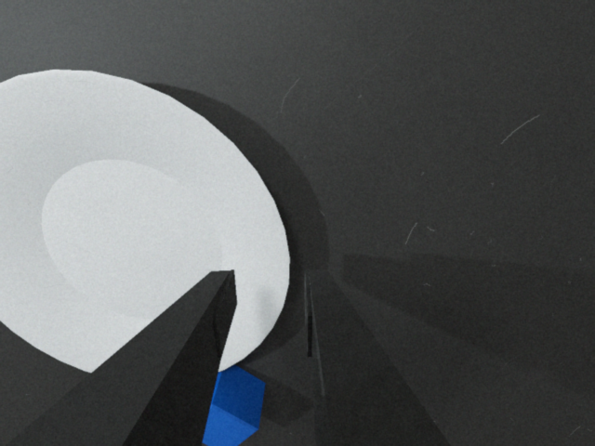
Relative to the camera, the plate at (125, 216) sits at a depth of 15.5 cm.
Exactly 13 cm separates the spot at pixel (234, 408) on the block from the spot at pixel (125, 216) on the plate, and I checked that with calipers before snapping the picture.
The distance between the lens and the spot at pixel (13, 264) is 16.4 cm.
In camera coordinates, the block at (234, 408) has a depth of 18 cm.
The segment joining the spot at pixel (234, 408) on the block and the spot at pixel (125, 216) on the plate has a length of 13 cm.
